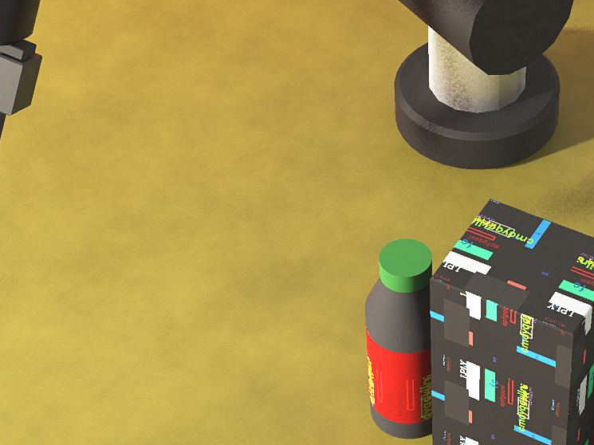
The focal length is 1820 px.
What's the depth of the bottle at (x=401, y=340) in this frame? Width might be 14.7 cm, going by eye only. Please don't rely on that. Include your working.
Physical size ≈ 3.8 cm
Edges: (367, 338), (430, 338)
Size in the image = 430 - 367 = 63 px
Distance from the camera = focal length × physical size / size in the image = 1820 × 3.8 / 63 = 109.8 cm
